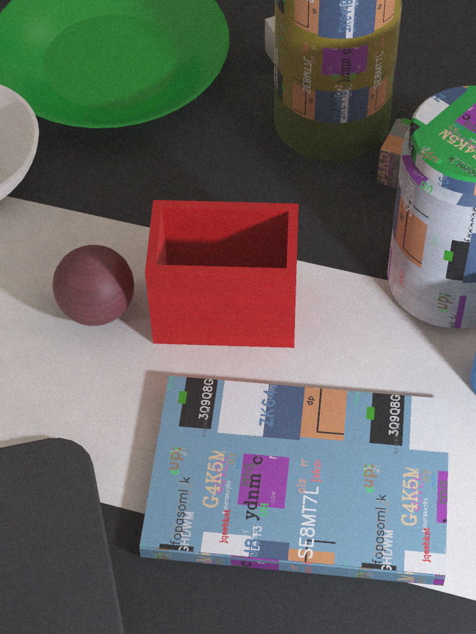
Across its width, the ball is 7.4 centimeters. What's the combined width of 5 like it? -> 37 centimeters
